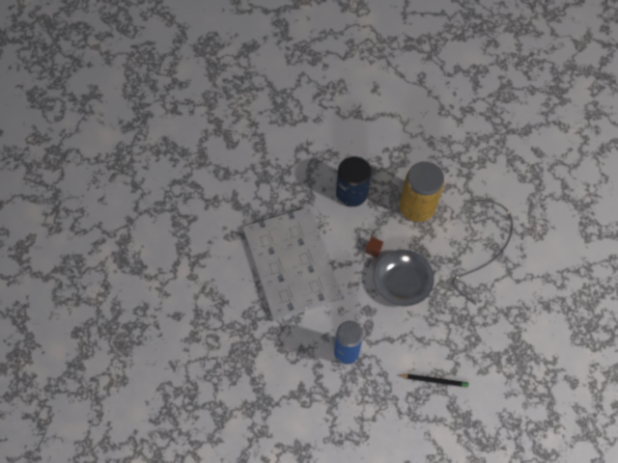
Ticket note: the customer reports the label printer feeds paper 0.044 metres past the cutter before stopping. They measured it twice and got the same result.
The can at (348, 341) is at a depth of 1.47 metres.
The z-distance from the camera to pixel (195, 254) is 1.7 metres.
